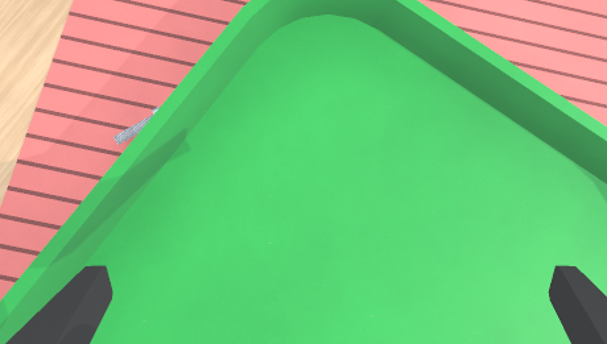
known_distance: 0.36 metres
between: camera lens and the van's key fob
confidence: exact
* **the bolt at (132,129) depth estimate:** 0.245 metres
